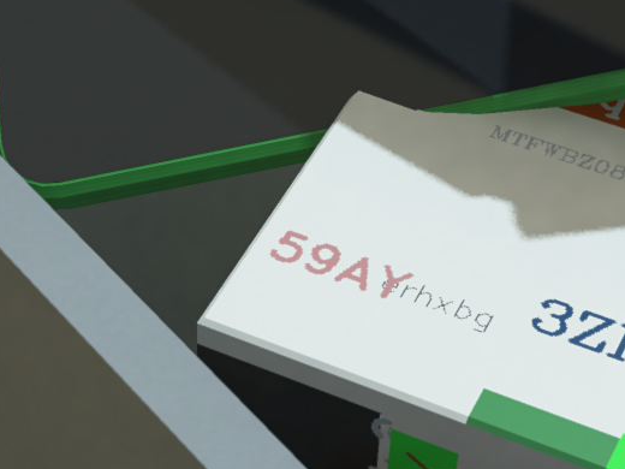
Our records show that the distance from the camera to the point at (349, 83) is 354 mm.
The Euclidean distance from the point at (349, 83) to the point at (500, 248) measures 41 mm.
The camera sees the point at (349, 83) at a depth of 354 mm.
